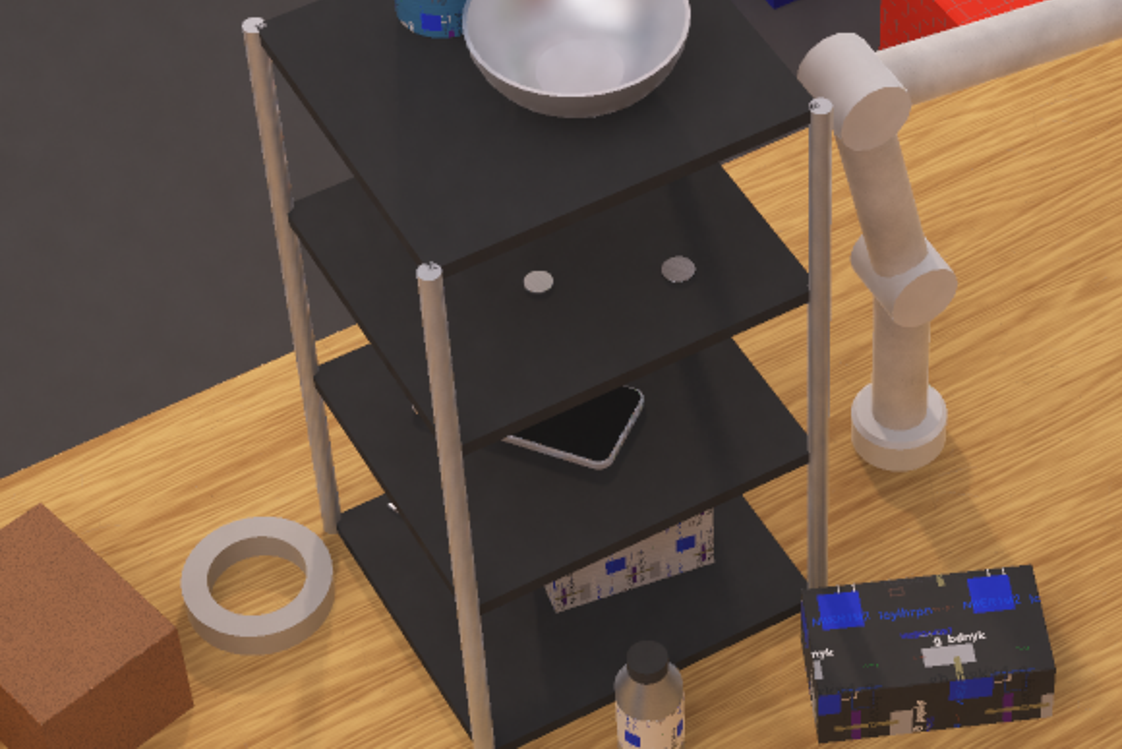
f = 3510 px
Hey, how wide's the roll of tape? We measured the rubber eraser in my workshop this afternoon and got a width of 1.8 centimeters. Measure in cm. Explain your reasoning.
Distance from the camera ~ 267.5 cm
Opposite edges: (184, 596), (334, 575)
Size in the image = sqrt((334 - 184)**2 + (596 - 575)**2) = 151 px
True size = distance from the camera * size in the image / focal length = 267.5 * 151 / 3510 = 11.5 cm
